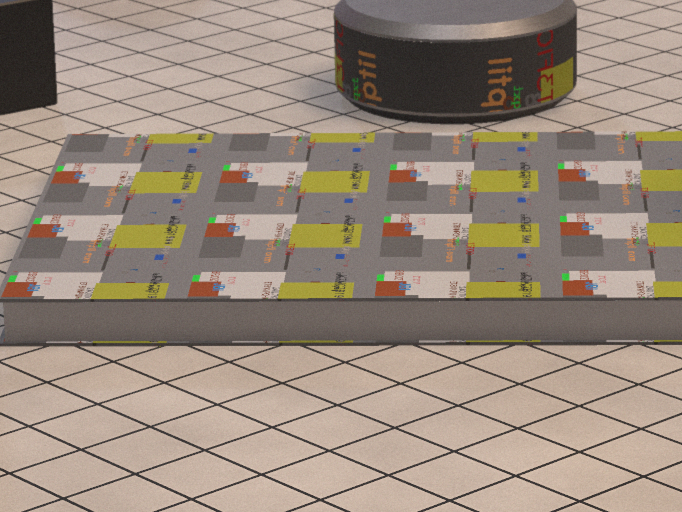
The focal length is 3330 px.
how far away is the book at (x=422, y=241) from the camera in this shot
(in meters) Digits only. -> 0.976
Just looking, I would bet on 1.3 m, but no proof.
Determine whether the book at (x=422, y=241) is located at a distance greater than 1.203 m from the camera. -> no
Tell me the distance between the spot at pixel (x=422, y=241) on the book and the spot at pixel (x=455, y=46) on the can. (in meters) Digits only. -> 0.164
